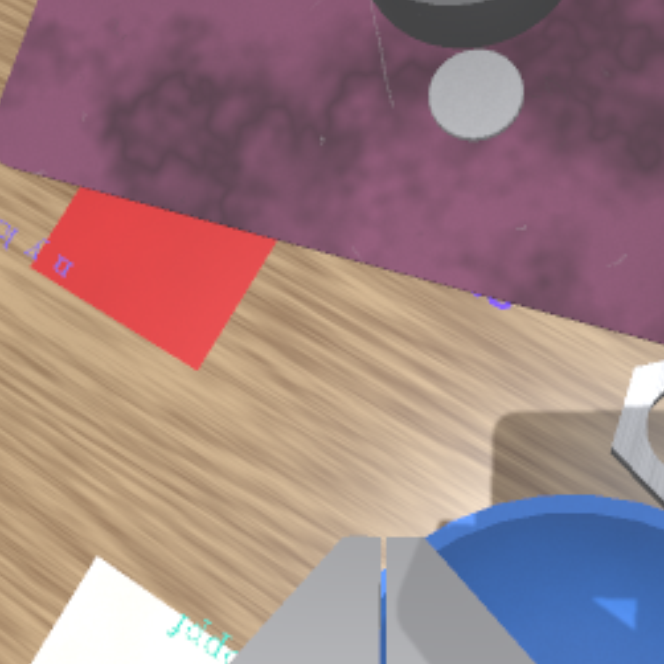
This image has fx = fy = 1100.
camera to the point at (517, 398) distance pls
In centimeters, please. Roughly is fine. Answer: 21 centimeters
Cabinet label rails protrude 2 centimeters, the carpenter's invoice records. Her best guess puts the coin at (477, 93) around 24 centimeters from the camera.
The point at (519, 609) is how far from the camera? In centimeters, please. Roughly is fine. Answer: 20 centimeters
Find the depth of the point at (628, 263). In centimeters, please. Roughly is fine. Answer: 21 centimeters
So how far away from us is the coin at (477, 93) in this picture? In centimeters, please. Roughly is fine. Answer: 22 centimeters
